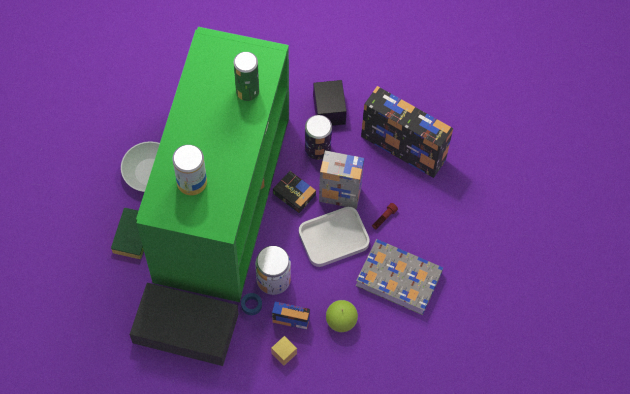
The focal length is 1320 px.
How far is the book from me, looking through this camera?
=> 10.3 ft.
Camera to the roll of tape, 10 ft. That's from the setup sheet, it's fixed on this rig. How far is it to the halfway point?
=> 5 ft.
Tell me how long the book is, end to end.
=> 0.6 ft.
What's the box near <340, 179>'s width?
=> 0.3 ft.
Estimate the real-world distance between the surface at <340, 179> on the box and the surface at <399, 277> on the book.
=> 0.9 ft.
